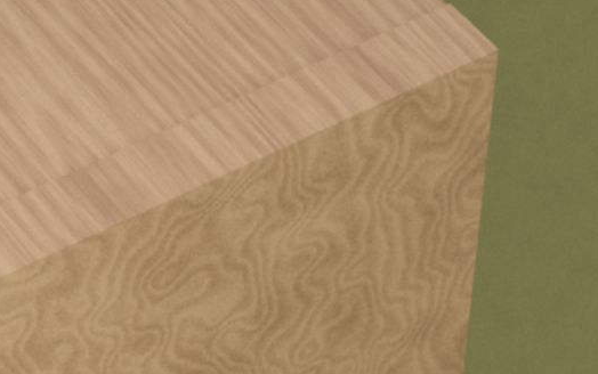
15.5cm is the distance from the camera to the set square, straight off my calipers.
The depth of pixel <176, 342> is 65.2cm.
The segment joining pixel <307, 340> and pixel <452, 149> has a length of 5.5cm.
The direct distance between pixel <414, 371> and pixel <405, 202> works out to 6.1cm.
